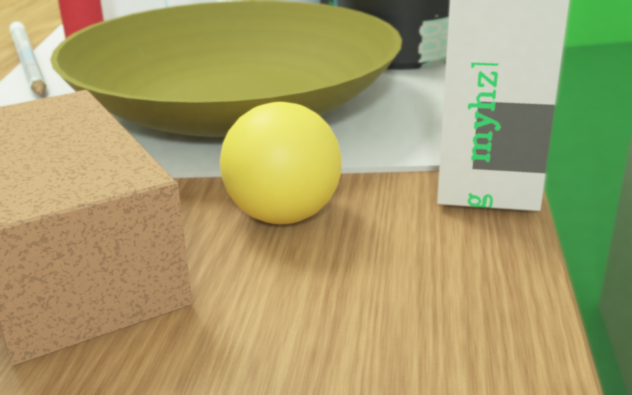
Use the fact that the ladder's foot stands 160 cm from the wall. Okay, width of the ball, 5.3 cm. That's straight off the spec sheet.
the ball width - 5.3 cm
